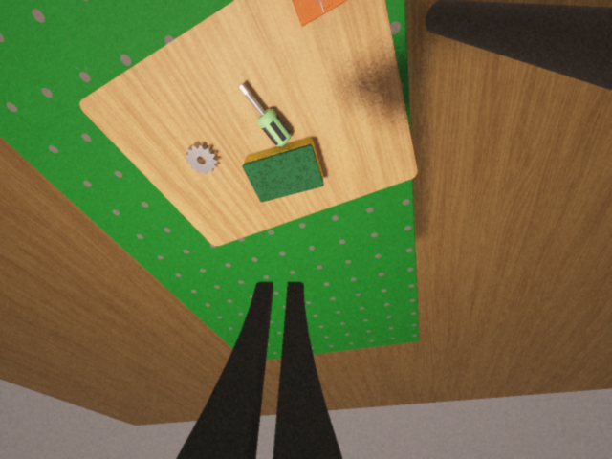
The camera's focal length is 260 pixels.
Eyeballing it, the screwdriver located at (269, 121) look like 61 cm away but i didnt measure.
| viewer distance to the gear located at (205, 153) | 33.6 cm |
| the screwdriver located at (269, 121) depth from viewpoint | 29.9 cm |
